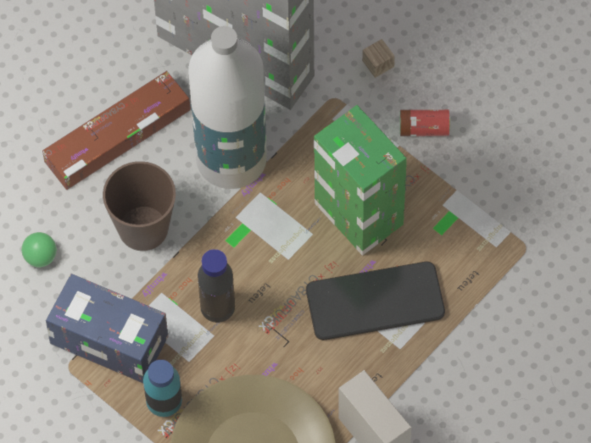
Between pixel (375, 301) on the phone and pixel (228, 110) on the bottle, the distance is 0.31 metres.
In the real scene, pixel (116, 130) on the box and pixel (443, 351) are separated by 0.49 metres, point to point.
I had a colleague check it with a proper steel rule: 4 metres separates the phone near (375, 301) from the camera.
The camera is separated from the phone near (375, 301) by 4 metres.
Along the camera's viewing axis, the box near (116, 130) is 4.07 metres out.
